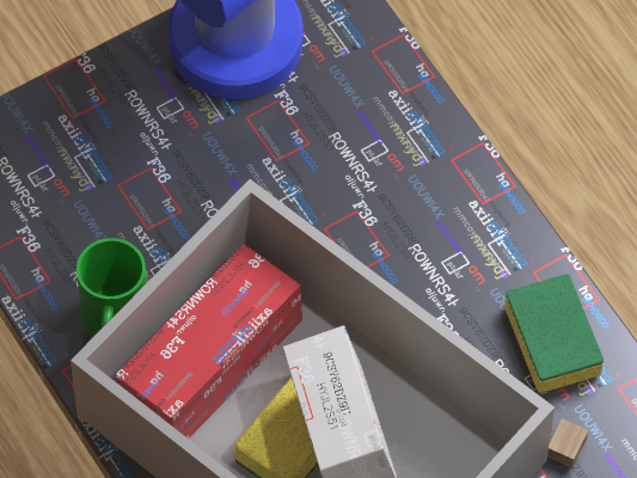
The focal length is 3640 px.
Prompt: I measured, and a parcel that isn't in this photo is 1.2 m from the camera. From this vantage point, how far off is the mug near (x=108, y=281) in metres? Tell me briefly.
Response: That's 3.61 m.

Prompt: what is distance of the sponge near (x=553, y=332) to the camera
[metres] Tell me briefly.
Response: 3.57 m.

